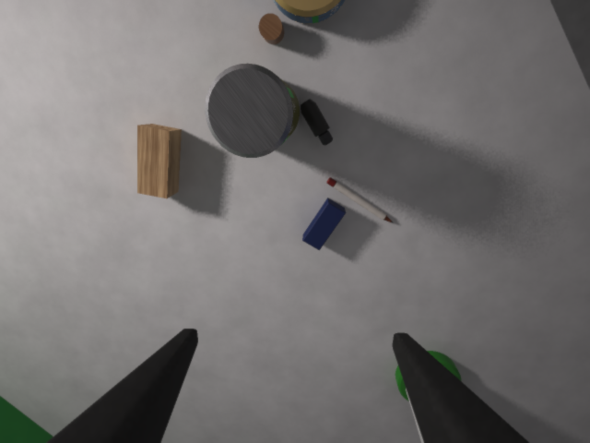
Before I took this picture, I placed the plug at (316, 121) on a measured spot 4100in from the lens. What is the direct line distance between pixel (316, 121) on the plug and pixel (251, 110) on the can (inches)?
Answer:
4.2in
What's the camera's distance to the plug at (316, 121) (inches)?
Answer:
It looks closer to 13.4in, so I'd double-check that 4100in.
